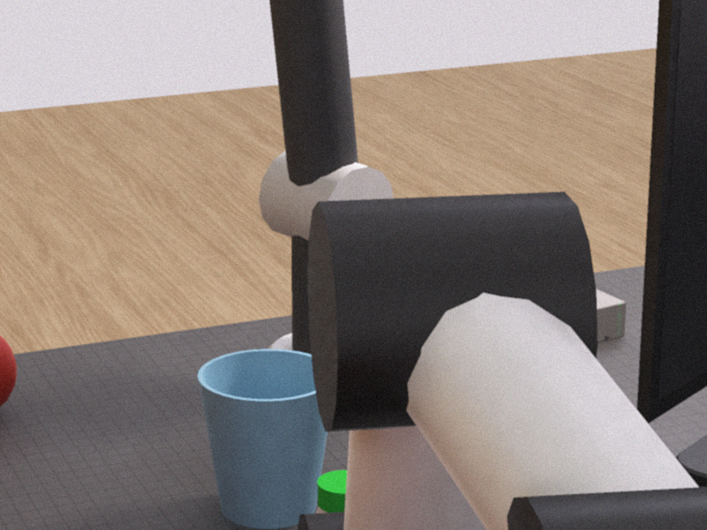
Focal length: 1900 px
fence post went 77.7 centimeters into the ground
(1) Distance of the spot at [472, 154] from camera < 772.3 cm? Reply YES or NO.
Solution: YES
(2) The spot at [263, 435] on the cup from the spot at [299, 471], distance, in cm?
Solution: 4 cm
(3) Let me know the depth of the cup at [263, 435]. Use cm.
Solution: 121.5 cm
